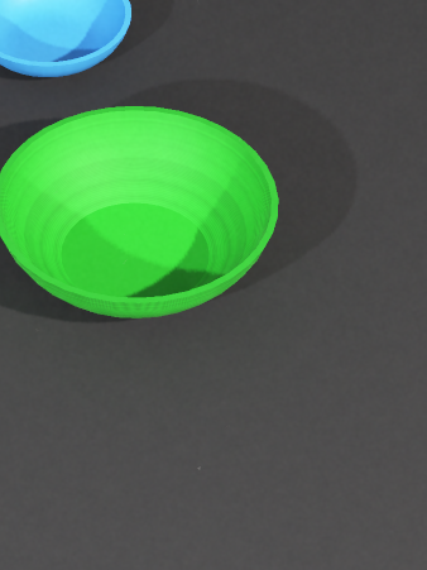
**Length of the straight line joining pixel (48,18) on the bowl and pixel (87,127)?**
11.7 centimetres

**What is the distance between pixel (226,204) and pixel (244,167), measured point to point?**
1.9 centimetres

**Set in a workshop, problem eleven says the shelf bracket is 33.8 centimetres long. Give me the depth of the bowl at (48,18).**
111.3 centimetres

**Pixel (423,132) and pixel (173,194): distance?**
12.9 centimetres

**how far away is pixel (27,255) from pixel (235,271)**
9.4 centimetres

